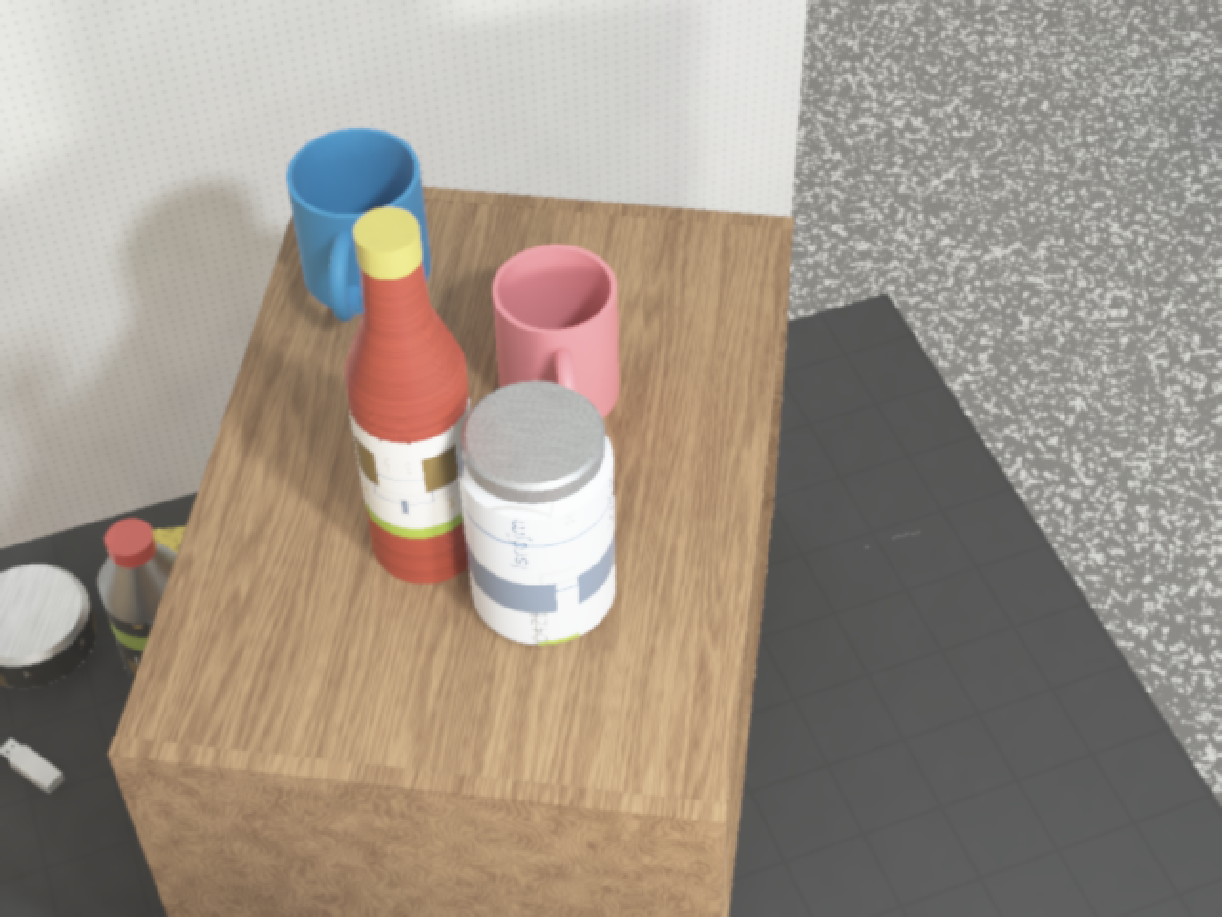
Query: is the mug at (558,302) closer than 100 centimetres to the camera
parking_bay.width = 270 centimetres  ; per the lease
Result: no
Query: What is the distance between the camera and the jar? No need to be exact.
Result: 100 centimetres
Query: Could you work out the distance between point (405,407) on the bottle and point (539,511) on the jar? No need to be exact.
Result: 8 centimetres
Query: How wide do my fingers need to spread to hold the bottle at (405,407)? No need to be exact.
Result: 6 centimetres
